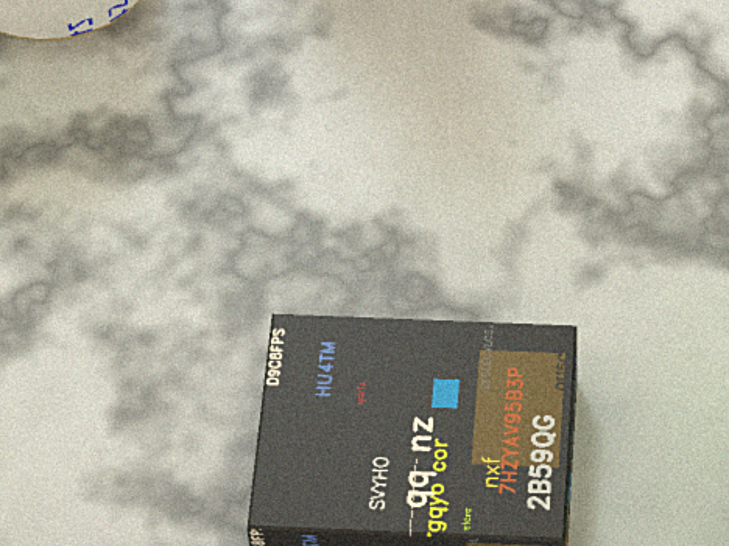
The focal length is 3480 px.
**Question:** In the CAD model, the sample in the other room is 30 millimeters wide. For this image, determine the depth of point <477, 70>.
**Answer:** Looks like 1061 millimeters.

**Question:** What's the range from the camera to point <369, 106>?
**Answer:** I'd estimate 1055 millimeters.

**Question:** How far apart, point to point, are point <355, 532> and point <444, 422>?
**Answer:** Just about 41 millimeters.

